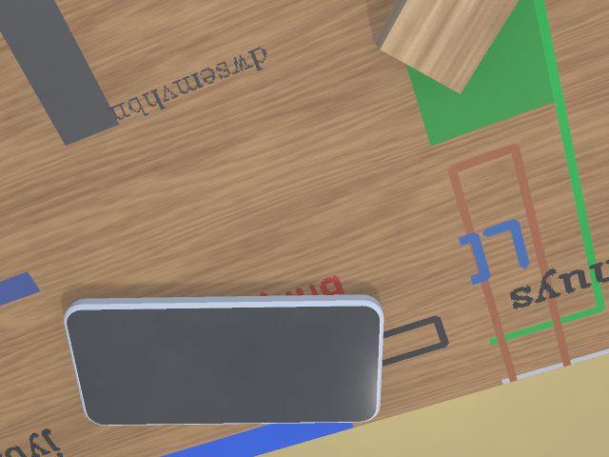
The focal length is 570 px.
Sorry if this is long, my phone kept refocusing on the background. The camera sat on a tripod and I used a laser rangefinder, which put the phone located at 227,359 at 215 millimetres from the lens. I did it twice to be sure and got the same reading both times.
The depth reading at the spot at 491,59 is 177 millimetres.
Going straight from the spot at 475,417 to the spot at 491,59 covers 850 millimetres.
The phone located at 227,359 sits 215 millimetres from the camera.
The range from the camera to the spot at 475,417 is 918 millimetres.
